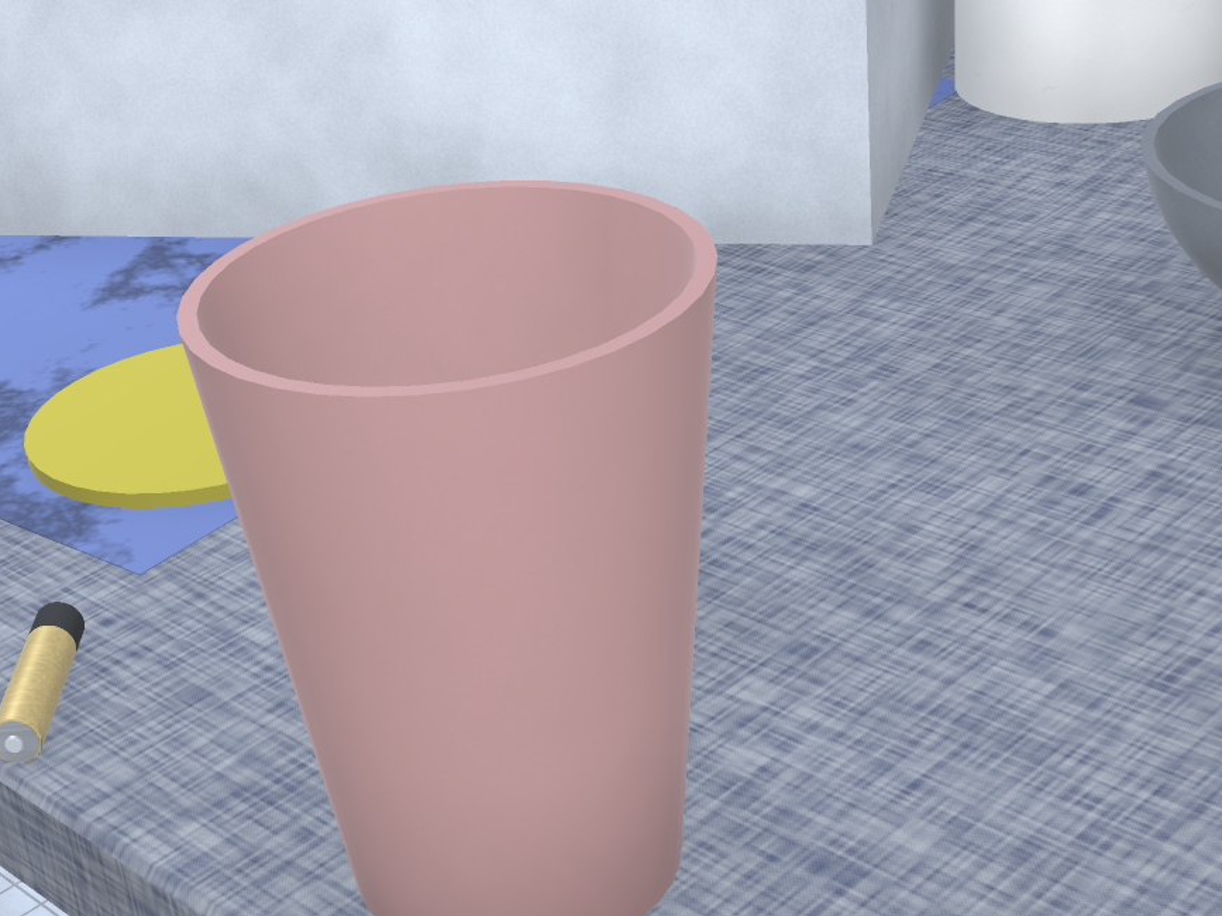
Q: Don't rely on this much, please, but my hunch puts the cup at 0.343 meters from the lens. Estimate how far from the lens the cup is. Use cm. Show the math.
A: Actual span ≈ 6.8 cm
Edge pixels: (276, 636), (701, 499)
Span in the image = √((701 - 276)² + (636 - 499)²) = 447 px
Focal length ≈ 2110 px
Distance = focal length · actual span / span in the image = 2110 · 6.8 / 447 = 32.1 cm
